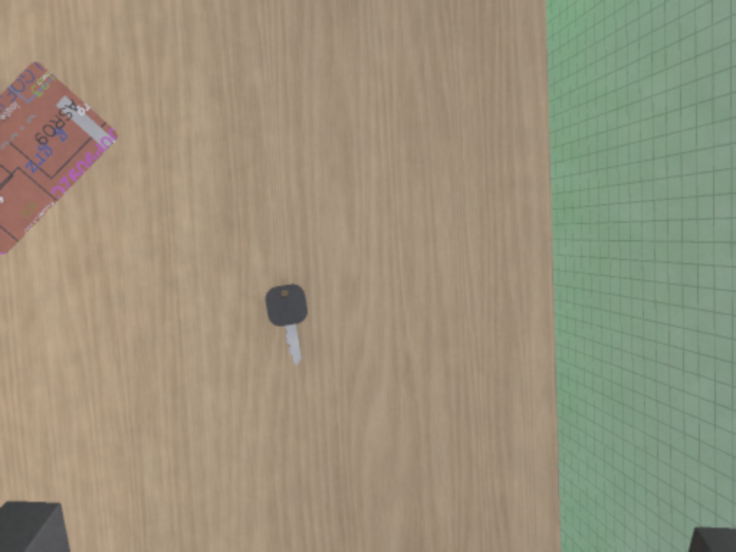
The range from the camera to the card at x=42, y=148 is 30.7 cm.
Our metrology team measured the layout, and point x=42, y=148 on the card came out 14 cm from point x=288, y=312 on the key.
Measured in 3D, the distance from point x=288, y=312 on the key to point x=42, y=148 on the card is 14 cm.
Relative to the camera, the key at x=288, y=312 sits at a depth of 30.7 cm.
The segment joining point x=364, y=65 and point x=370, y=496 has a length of 22.7 cm.
